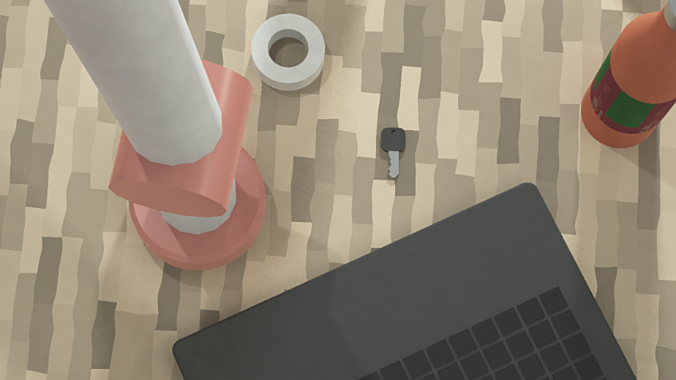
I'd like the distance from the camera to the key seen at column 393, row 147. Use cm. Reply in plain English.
The z-distance from the camera to the key seen at column 393, row 147 is 118.3 cm.

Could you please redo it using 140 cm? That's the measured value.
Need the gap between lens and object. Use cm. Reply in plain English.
The depth of the key seen at column 393, row 147 is 140 cm.

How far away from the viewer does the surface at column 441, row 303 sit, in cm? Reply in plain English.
Relative to the camera, the surface at column 441, row 303 sits at a depth of 135.4 cm.

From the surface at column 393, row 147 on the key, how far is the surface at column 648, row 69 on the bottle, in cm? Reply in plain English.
Going straight from the surface at column 393, row 147 on the key to the surface at column 648, row 69 on the bottle covers 26.7 cm.

